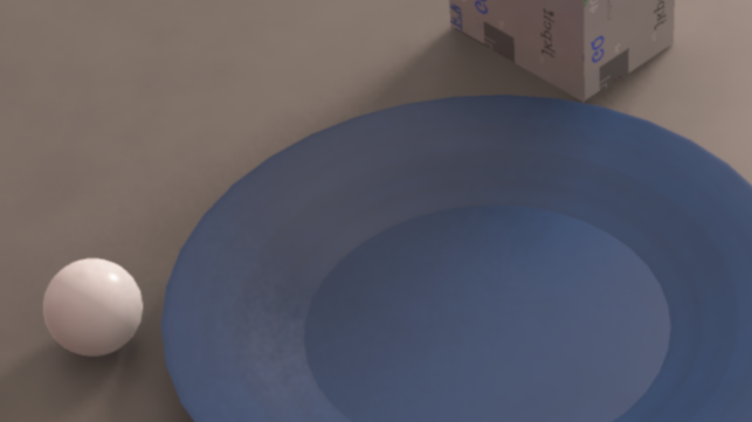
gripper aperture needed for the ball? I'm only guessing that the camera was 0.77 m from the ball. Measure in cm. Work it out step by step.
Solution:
Distance from the camera ≈ 87.6 cm
Endpoints: (58, 273), (127, 342)
Size in the image = √((127 − 58)² + (342 − 273)²) = 98 px
Focal length ≈ 2160 px
Real size = distance from the camera × size in the image / focal length = 87.6 × 98 / 2160 = 4.0 cm
